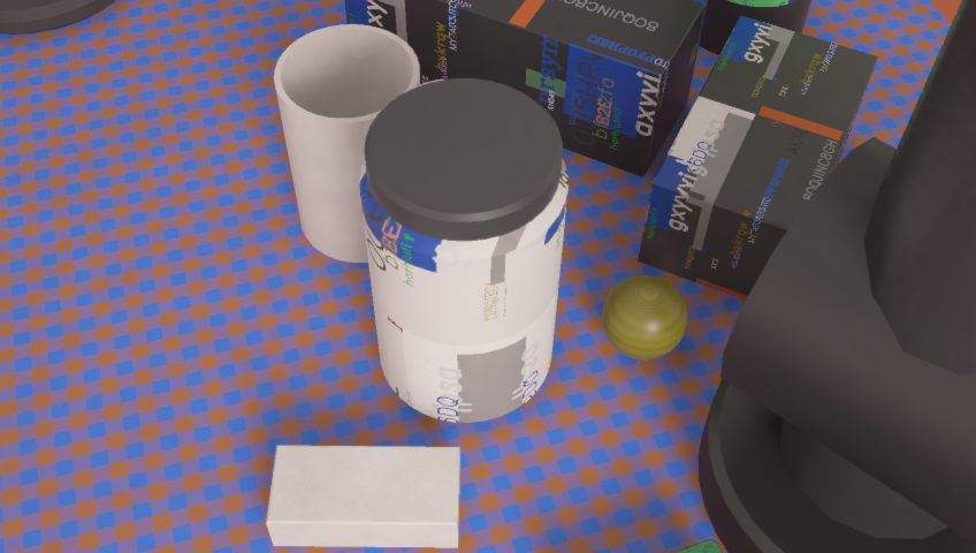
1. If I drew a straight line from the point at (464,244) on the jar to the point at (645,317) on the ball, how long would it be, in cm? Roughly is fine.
about 13 centimeters
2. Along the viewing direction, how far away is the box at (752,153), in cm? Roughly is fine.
about 54 centimeters
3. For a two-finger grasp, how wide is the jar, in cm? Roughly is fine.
about 8 centimeters
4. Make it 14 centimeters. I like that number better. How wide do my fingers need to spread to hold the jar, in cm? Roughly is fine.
about 8 centimeters
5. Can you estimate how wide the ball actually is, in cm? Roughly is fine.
about 4 centimeters
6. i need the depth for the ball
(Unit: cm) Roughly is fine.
about 51 centimeters
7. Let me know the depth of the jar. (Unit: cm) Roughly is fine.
about 41 centimeters
